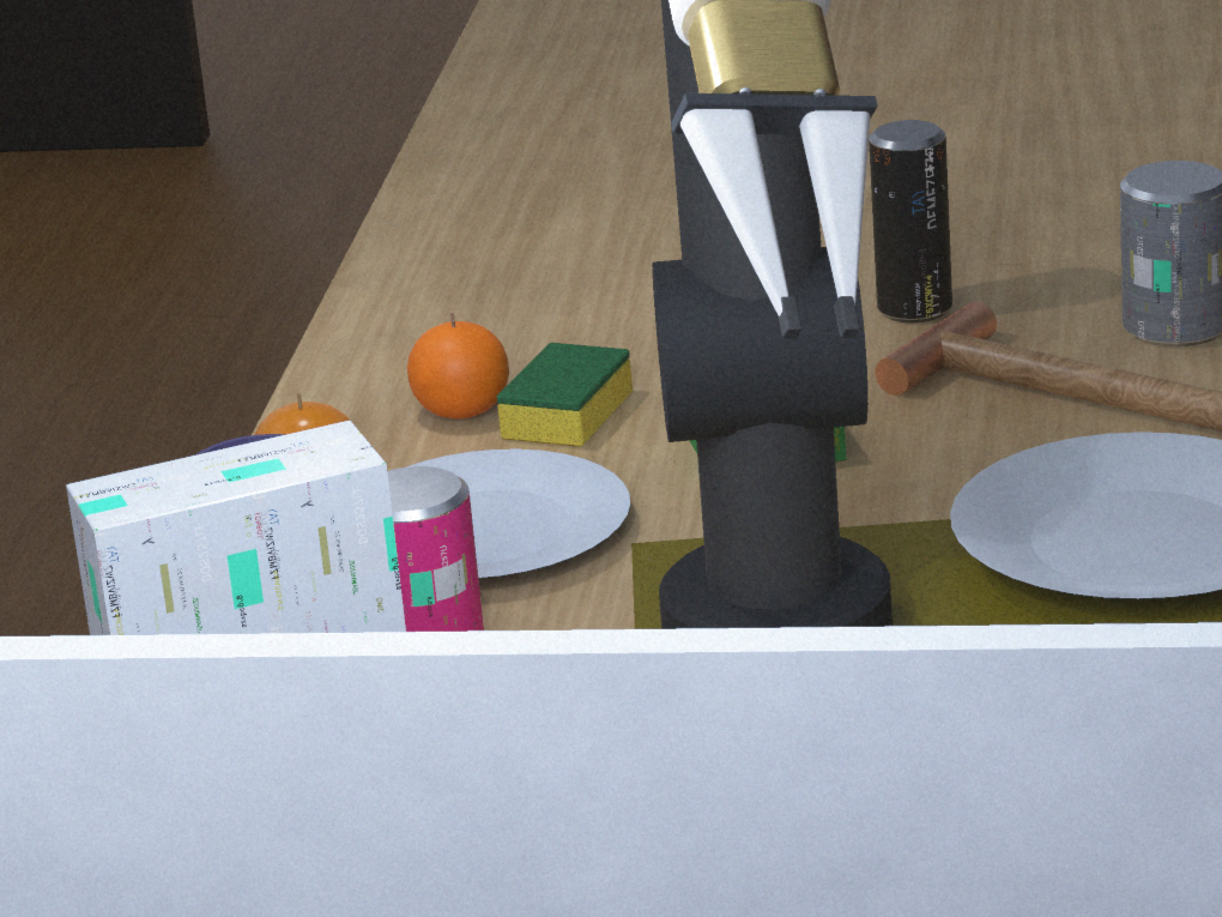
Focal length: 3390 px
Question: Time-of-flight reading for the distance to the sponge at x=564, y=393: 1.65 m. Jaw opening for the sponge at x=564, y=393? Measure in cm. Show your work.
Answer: Depth = 165.0 cm, as given
Opposite edges: (504, 389), (623, 399)
Span in pixels = √((623 - 504)² + (399 - 389)²) = 119 px
Actual span = depth × span in pixels / focal length = 165.0 × 119 / 3390 = 5.8 cm
